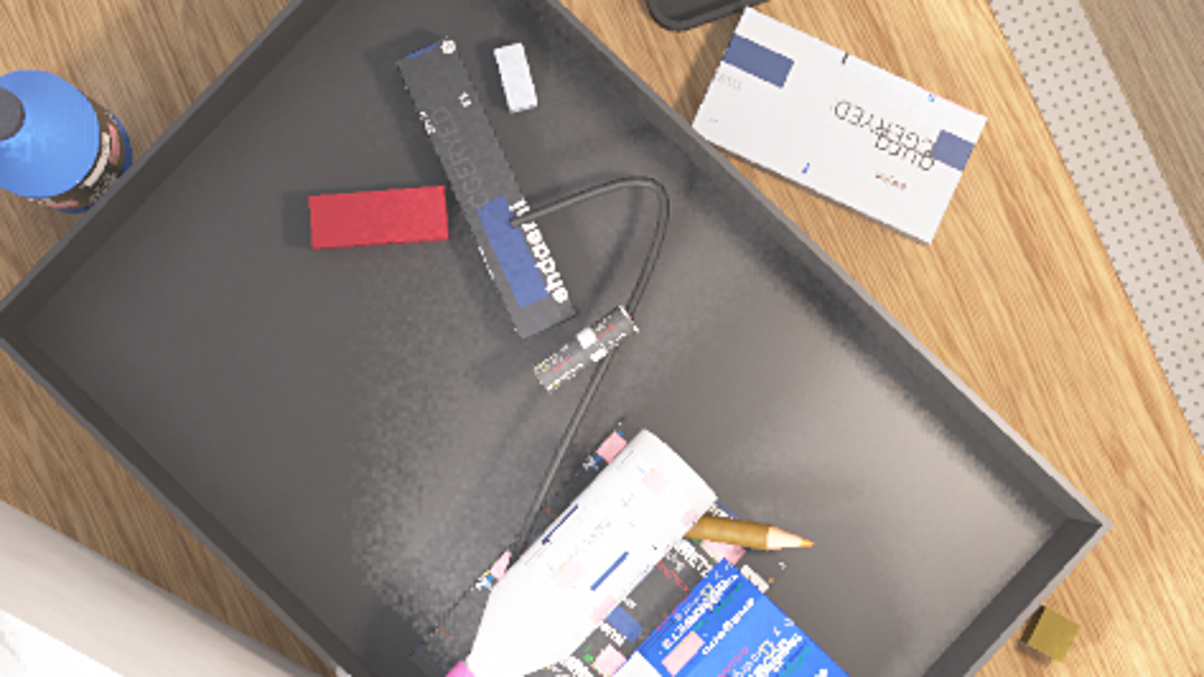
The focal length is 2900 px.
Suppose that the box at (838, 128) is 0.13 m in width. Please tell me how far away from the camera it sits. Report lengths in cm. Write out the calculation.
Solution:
True size ≈ 13.0 cm (given)
Endpoints: (806, 192), (867, 61)
Size in the image = √((867 - 806)² + (192 - 61)²) = 145 px
Depth = focal length · true size / size in the image = 2900 · 13.0 / 145 = 260.0 cm
